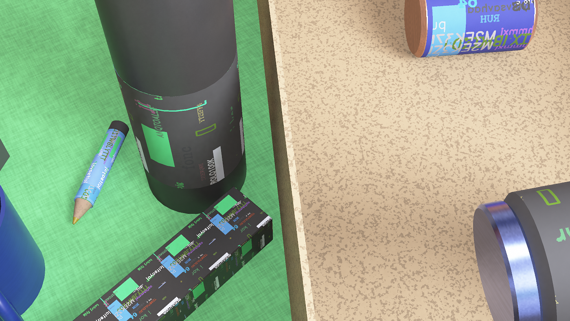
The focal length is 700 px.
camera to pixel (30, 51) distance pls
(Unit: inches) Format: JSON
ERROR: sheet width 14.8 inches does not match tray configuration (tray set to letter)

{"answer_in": 27.9}

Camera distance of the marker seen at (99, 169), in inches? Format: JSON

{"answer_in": 23.9}

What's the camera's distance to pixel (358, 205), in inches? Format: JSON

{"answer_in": 23.7}

